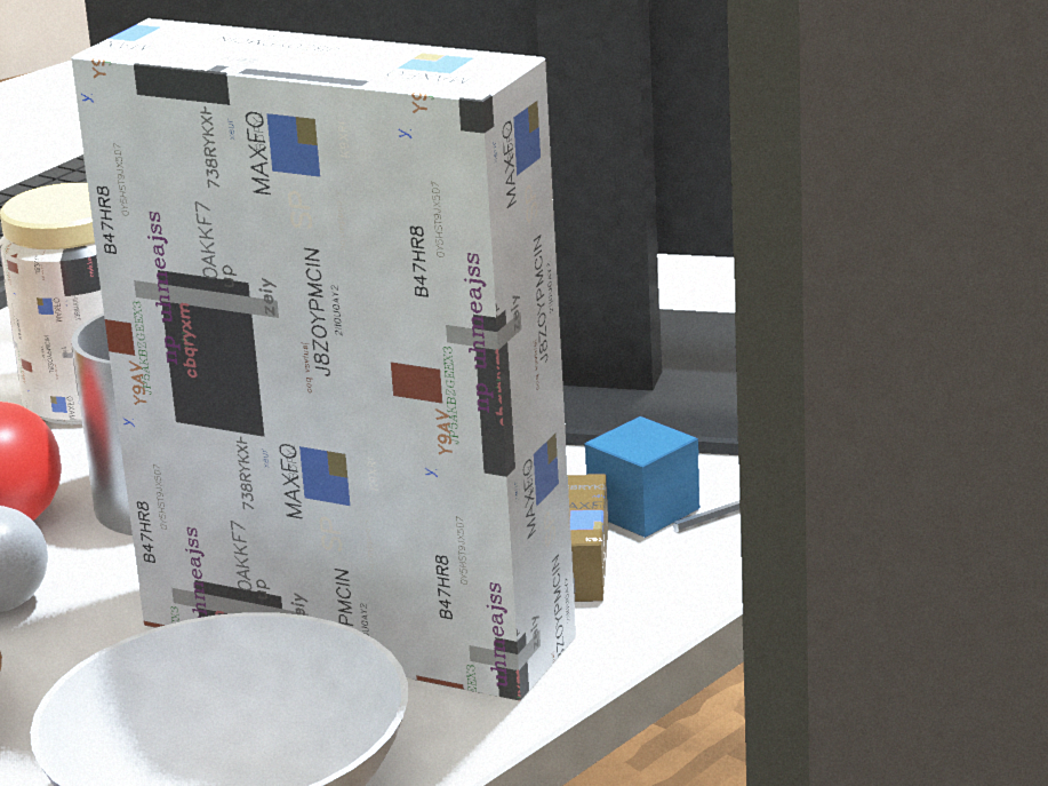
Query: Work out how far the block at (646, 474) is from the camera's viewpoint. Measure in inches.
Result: Roughly 49.1 inches from the viewpoint.
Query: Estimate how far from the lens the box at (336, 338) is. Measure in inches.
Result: The box at (336, 338) sits about 42.8 inches away.
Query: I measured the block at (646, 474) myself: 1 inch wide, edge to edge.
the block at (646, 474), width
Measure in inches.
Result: It's 1 inch, as stated.
